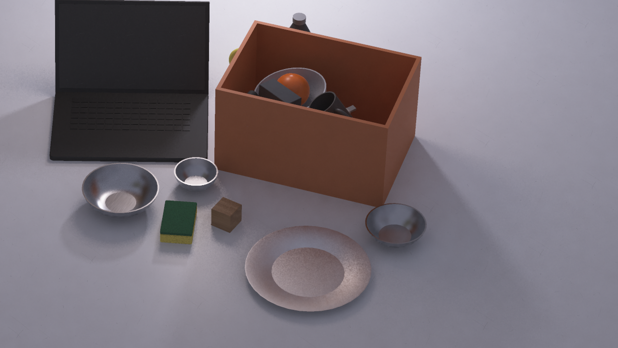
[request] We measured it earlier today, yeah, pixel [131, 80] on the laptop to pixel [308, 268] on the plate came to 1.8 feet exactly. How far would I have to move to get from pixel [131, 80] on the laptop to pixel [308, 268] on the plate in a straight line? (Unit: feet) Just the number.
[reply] 1.8
